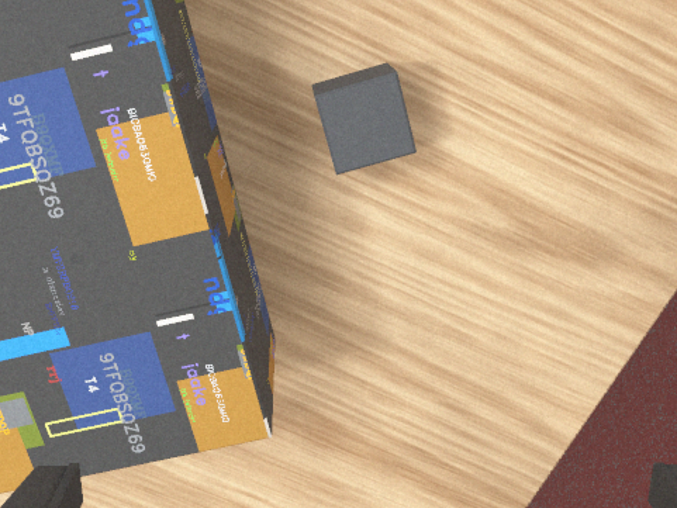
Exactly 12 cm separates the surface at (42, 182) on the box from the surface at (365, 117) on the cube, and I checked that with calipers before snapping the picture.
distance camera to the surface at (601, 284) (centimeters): 35
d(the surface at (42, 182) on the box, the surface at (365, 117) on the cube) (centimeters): 12
